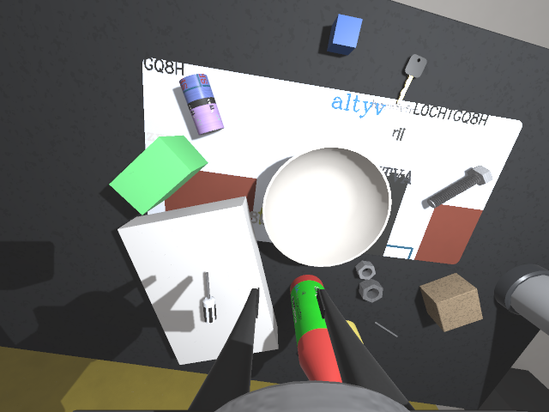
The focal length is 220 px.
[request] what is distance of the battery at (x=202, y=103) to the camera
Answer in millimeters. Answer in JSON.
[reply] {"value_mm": 255}
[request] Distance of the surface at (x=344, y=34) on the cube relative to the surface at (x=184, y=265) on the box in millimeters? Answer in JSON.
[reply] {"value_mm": 342}
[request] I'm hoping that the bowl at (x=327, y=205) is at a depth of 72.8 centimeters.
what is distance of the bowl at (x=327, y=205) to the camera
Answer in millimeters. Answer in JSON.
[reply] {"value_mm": 328}
